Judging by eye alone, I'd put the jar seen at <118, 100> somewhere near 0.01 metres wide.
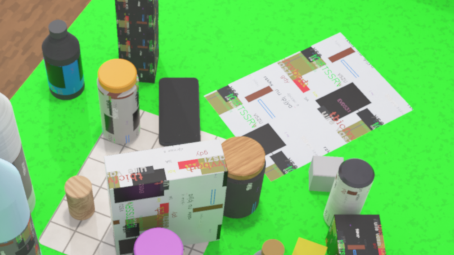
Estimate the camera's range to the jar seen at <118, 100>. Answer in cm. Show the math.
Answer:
Real size: about 6.4 cm
Opposite edges: (99, 102), (139, 100)
Apparent size = sqrt((139 - 99)^2 + (102 - 100)^2) = 40 px
Focal length: about 800 px
Depth = focal length * real size / apparent size = 800 * 6.4 / 40 = 128.0 cm
